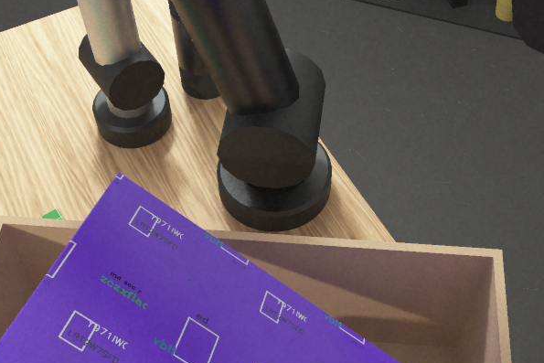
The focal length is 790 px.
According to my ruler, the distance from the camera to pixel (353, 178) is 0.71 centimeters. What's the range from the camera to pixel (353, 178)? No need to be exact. That 0.71 centimeters doesn't fit this picture. I'd estimate 189 centimeters.
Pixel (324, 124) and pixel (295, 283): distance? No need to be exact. 134 centimeters.
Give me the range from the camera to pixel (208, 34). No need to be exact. 64 centimeters.
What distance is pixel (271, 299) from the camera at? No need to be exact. 56 centimeters.
